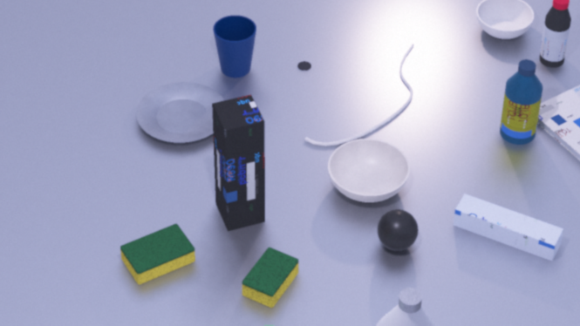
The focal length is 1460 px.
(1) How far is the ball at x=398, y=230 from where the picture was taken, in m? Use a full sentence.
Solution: Along the camera's viewing axis, the ball at x=398, y=230 is 2.32m out.
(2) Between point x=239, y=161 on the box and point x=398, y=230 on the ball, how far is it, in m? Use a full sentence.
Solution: The vector from point x=398, y=230 on the ball to point x=239, y=161 on the box has a length of 0.28m.
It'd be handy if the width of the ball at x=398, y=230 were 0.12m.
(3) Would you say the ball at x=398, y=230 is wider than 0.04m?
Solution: yep
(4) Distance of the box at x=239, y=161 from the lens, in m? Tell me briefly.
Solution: The box at x=239, y=161 sits 2.29m from the camera.
